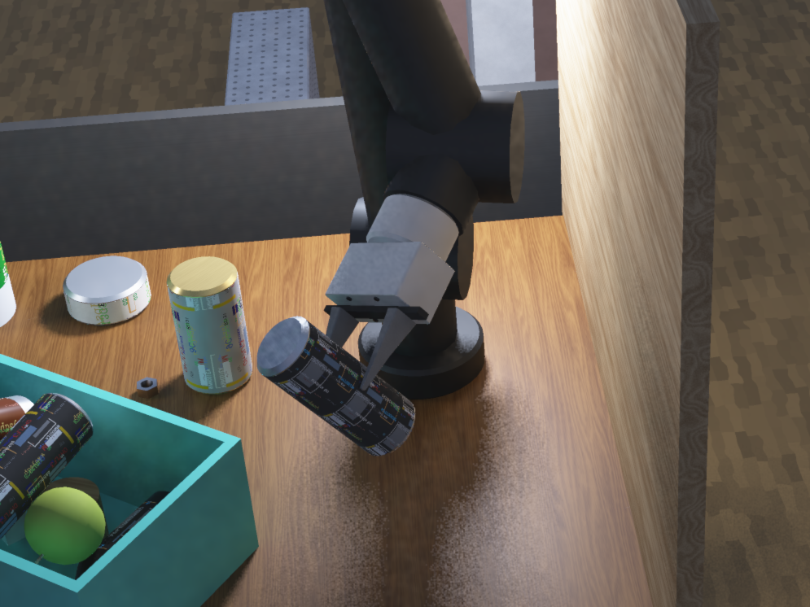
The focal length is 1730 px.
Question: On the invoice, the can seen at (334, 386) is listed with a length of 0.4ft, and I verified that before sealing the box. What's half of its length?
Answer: 0.2ft

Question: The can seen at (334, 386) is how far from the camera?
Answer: 3.8ft

